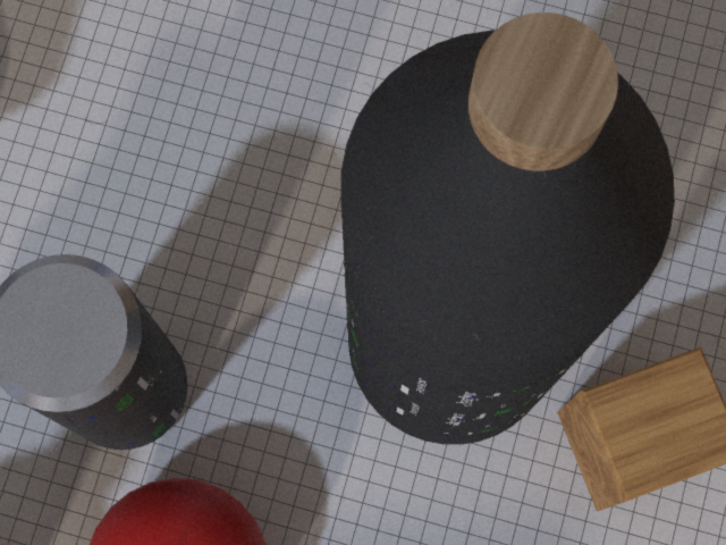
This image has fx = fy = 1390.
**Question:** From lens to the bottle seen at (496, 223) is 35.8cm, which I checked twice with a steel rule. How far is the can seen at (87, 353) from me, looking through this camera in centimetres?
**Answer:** about 50.7cm

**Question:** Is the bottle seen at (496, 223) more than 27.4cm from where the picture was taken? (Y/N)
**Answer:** Y

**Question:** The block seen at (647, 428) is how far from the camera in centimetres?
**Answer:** about 57.6cm

